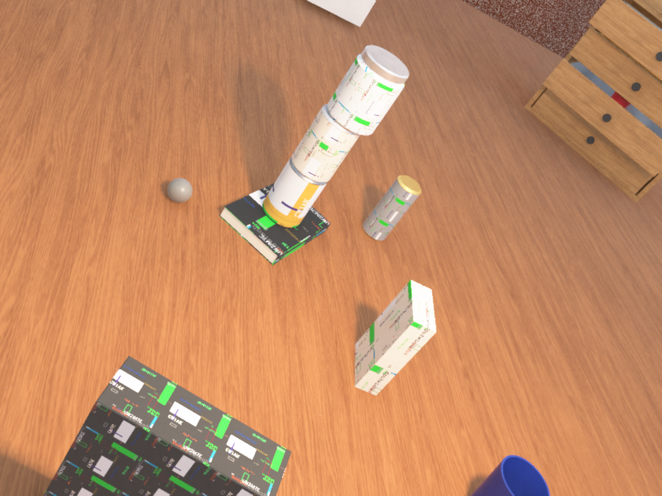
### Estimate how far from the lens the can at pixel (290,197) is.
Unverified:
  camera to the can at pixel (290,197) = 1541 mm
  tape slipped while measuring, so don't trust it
It's roughly 1153 mm from the lens.

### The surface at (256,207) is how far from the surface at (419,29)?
About 1593 mm.

